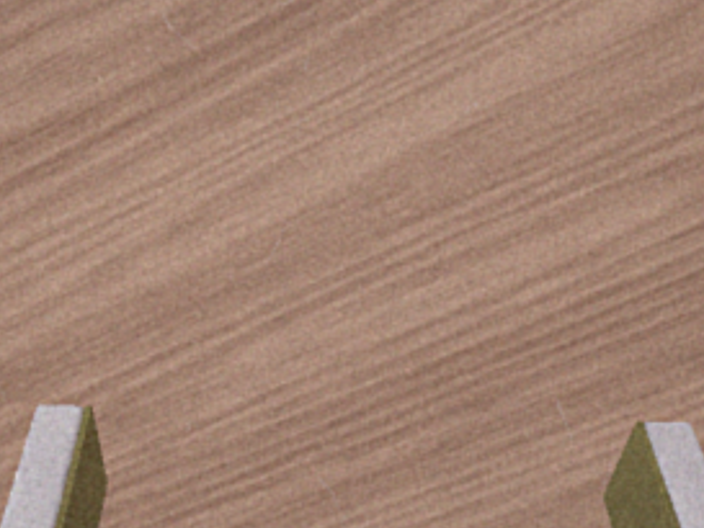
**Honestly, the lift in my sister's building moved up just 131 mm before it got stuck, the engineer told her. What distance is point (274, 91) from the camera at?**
approximately 187 mm

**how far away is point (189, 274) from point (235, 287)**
approximately 11 mm

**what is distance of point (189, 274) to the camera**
approximately 198 mm

